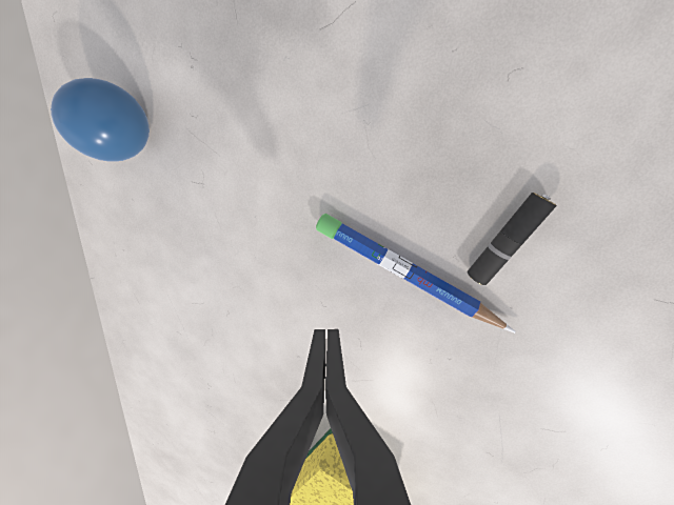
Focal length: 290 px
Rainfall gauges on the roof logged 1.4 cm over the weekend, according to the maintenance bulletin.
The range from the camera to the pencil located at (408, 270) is 14 cm.
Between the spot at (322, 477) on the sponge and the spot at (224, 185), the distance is 20 cm.
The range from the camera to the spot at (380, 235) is 15 cm.
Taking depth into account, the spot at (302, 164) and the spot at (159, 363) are 23 cm apart.
